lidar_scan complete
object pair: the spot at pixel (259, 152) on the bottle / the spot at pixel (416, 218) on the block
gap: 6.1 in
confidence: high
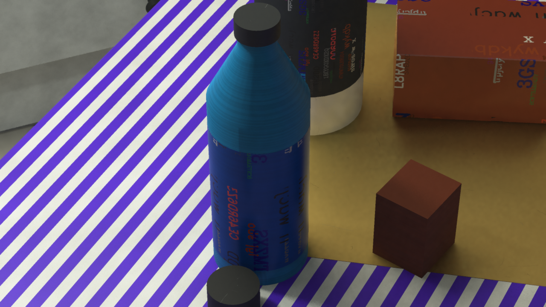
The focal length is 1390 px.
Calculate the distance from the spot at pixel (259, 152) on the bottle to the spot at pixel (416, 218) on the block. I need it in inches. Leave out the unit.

6.1

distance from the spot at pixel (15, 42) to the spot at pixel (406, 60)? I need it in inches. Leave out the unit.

48.7

